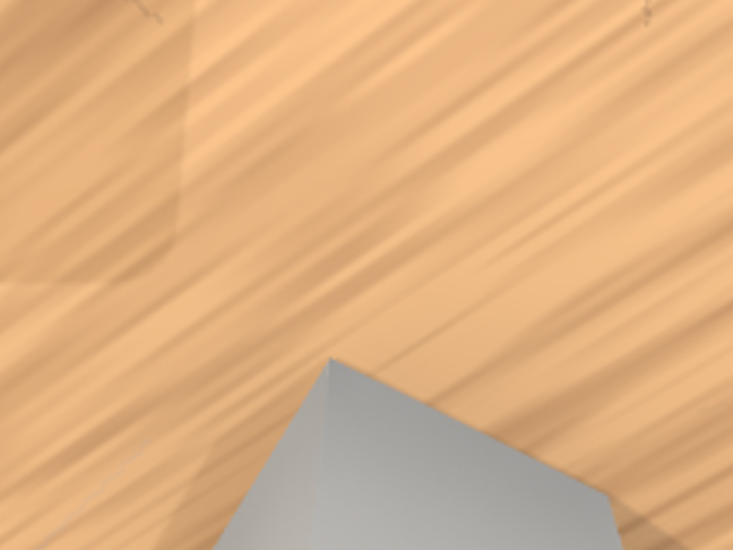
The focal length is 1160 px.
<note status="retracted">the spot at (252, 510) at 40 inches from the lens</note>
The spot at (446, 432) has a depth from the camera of 6 inches.
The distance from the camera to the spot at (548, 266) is 6 inches.
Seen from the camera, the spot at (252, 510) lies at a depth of 6 inches.
